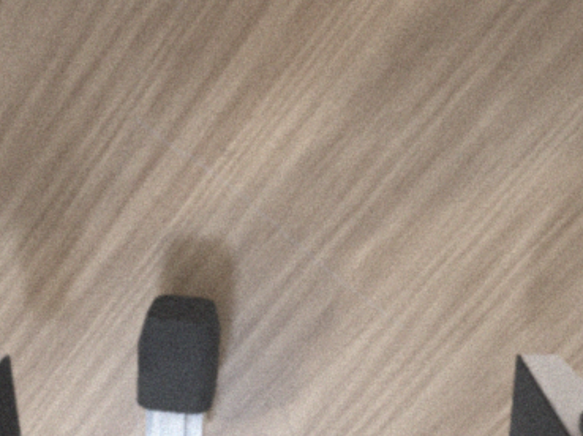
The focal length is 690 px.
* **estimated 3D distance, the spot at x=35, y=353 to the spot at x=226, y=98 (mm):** 71
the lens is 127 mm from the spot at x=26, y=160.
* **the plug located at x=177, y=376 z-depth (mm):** 125
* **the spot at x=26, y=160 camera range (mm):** 127
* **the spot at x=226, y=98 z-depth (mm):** 122
